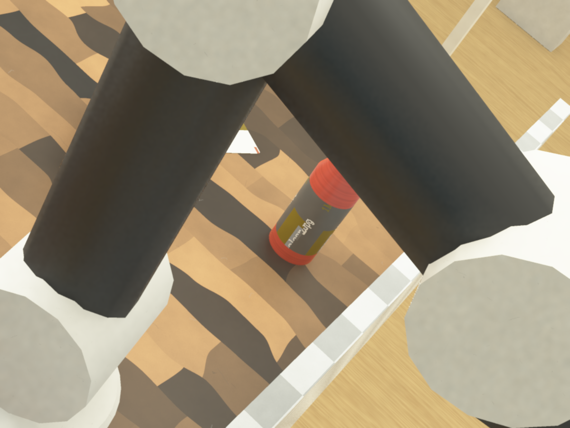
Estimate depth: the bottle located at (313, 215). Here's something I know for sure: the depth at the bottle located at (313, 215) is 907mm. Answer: 907mm
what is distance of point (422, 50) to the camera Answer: 454mm
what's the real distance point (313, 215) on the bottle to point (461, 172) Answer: 452mm
